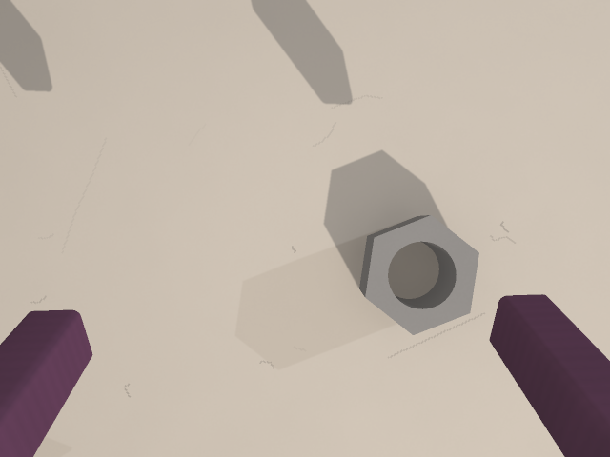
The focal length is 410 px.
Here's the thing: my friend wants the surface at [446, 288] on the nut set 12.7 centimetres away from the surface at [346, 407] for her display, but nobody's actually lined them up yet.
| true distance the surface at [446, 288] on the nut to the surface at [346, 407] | 5.5 centimetres. |
